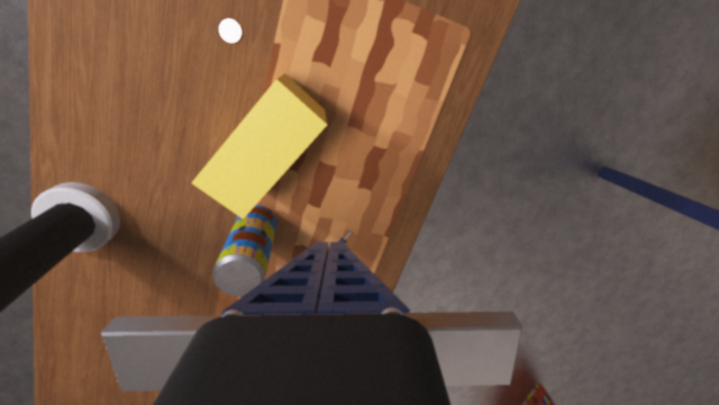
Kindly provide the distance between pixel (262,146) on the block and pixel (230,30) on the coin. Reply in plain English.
Around 15 cm, point to point.
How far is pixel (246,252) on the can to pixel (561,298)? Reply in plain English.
~197.3 cm
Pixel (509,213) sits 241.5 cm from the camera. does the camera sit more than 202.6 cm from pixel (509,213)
yes
